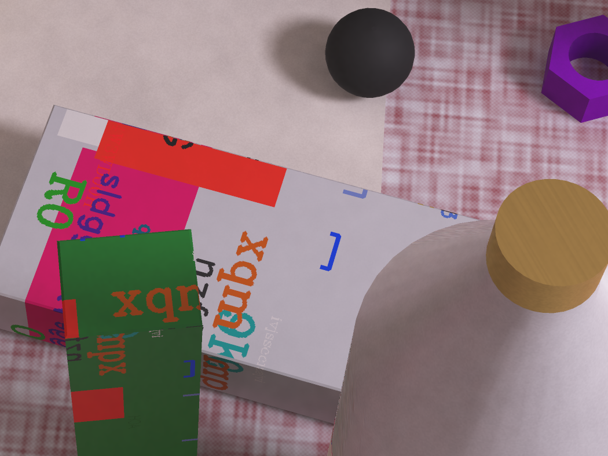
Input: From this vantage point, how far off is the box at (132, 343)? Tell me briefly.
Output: 62.5 centimeters, roughly.
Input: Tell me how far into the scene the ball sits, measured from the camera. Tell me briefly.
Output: I'd say 83.8 centimeters.
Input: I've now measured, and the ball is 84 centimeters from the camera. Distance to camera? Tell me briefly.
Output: 84 centimeters, going by the figure you gave.
